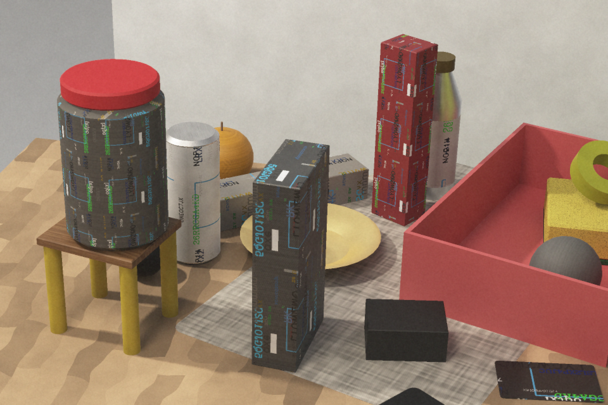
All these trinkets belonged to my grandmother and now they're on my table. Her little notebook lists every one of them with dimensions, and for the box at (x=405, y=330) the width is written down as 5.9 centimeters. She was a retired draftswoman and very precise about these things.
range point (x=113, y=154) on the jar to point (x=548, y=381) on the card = 33.9 centimeters.
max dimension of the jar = 13.2 centimeters.
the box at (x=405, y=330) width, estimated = 5.9 centimeters.
